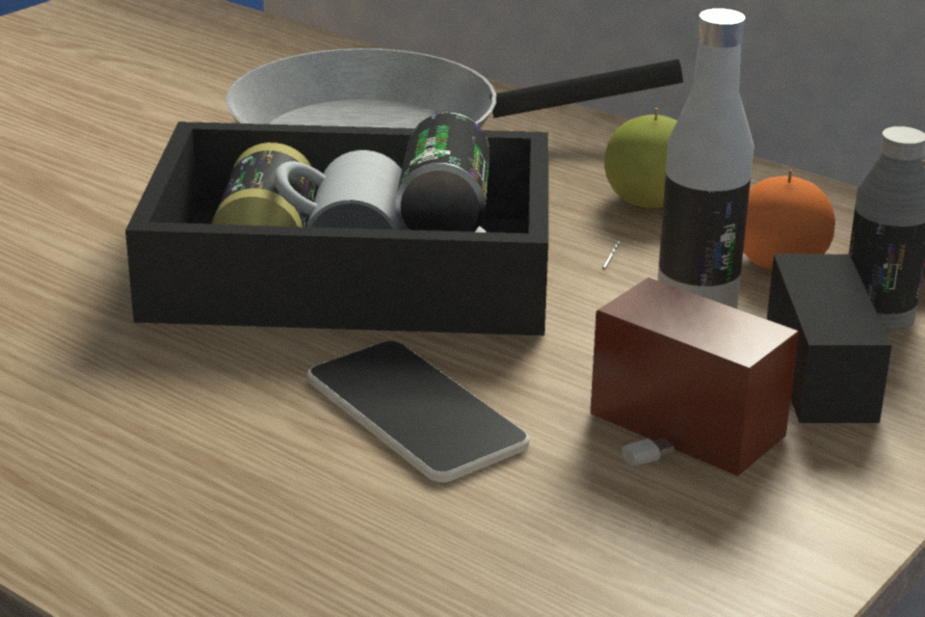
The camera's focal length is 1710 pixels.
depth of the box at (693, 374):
1076 mm
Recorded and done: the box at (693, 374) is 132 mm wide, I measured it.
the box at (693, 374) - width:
132 mm
